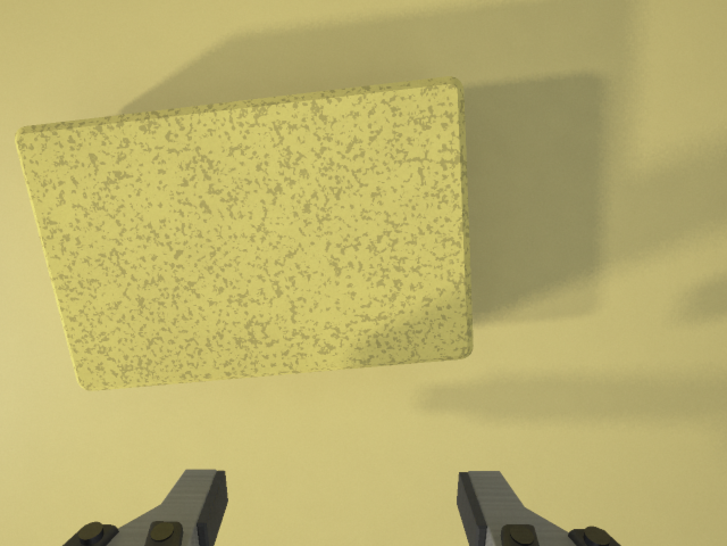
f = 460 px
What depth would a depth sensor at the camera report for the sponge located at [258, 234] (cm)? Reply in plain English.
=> 11 cm, roughly.
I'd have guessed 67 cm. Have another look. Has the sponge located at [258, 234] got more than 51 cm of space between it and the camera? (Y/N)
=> N.
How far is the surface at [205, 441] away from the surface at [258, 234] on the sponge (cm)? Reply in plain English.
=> roughly 9 cm
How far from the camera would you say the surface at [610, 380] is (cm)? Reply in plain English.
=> Approximately 16 cm.
